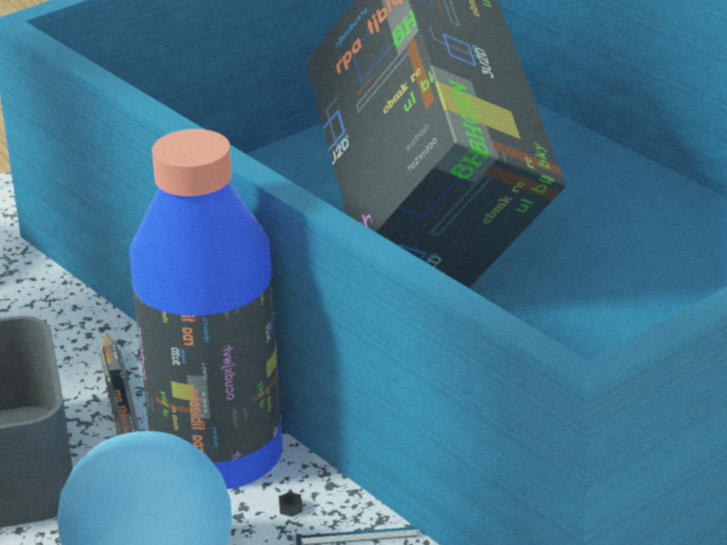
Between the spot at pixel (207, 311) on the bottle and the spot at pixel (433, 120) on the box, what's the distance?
15.8 cm
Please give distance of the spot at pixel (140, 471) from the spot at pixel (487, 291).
26.1 cm
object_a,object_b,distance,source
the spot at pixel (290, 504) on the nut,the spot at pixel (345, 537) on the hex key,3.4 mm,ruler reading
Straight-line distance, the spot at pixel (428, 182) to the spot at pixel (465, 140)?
2.6 cm
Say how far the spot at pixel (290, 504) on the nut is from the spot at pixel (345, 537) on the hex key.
I think there's been a mix-up: it looks like 3.4 cm, not 3.4 mm.
